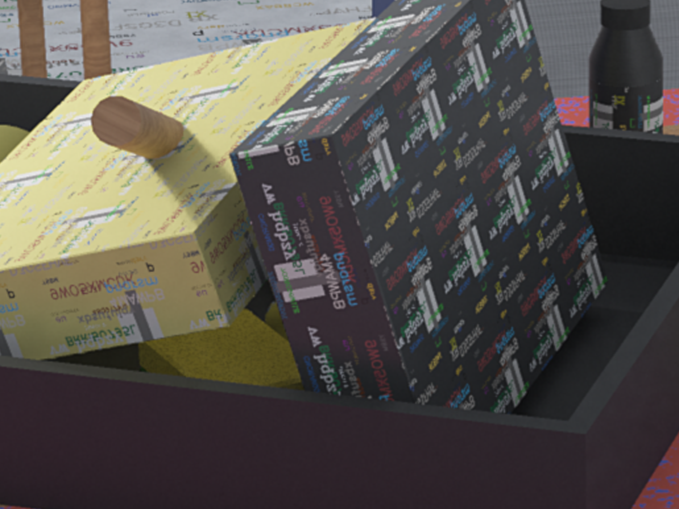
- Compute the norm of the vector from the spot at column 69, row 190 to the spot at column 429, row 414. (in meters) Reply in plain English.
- 0.27 m
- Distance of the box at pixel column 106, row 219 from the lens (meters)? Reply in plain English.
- Approximately 1.81 m.
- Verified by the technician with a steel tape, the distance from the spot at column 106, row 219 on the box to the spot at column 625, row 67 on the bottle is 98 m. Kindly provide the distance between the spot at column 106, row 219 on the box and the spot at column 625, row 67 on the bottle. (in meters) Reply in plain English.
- I think there's been a mix-up: it looks like 0.44 m, not 98 m.
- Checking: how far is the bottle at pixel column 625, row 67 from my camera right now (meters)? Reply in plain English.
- Roughly 2.14 m from the viewpoint.
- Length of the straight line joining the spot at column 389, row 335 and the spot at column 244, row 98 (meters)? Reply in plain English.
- It's about 0.25 m.
